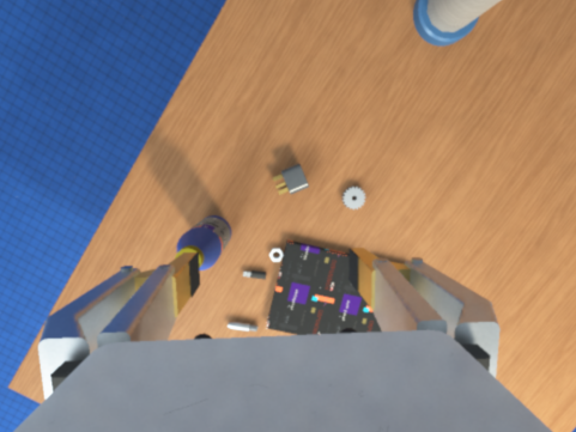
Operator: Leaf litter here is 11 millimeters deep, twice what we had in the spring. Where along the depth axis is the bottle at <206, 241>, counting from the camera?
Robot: 380 millimeters
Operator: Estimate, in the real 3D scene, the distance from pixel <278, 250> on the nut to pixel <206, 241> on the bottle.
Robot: 144 millimeters
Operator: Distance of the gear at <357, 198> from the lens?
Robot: 482 millimeters
